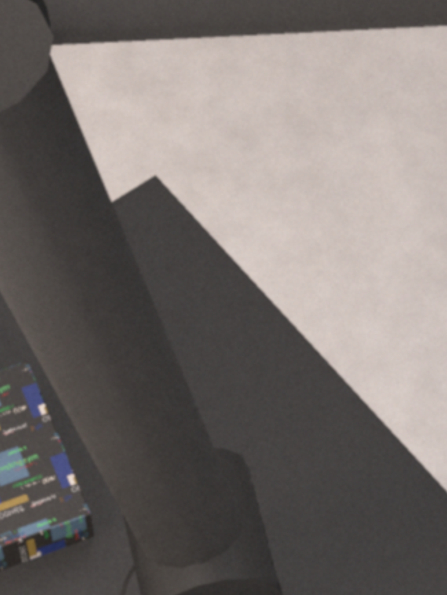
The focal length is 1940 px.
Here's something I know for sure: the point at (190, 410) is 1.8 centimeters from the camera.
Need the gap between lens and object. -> It looks closer to 108.3 centimeters, so I'd double-check that 1.8 centimeters.
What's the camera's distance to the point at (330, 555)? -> Around 140.1 centimeters.
